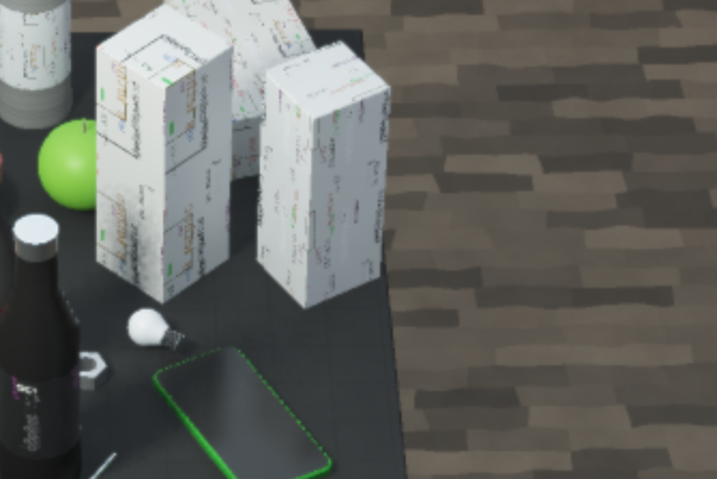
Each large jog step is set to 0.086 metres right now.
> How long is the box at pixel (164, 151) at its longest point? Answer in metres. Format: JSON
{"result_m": 0.23}
